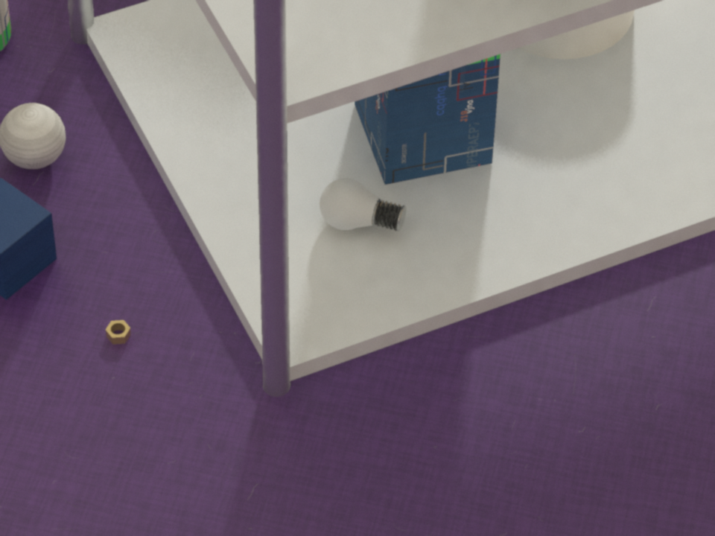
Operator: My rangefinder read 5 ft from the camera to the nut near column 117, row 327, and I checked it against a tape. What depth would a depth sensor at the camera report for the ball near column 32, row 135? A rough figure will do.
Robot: roughly 5 ft
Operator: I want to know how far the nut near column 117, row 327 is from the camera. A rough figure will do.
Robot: 5 ft
